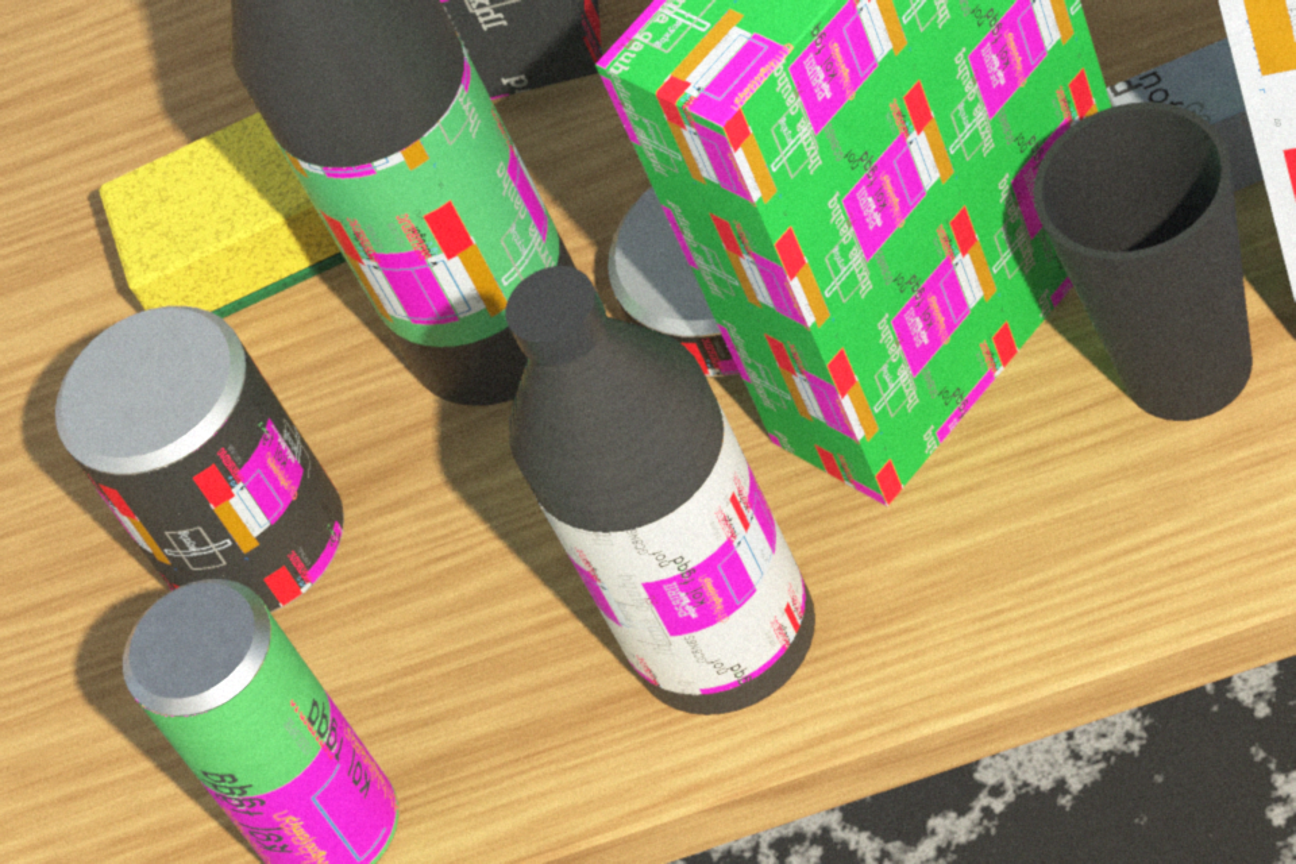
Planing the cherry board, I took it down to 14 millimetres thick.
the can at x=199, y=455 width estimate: 72 millimetres
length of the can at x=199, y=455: 126 millimetres
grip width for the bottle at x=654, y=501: 68 millimetres
